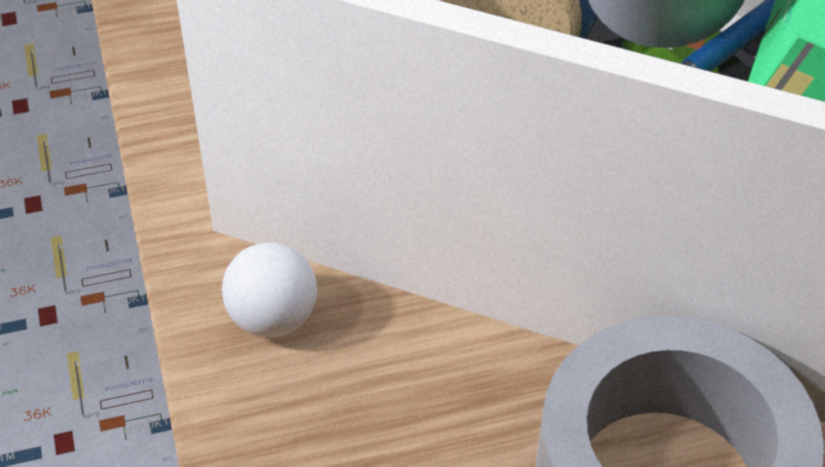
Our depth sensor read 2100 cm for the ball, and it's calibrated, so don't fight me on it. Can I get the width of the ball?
I'd say 4.2 cm.
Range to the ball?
Roughly 62.5 cm. The 2100 cm figure must have the wrong number or unit.
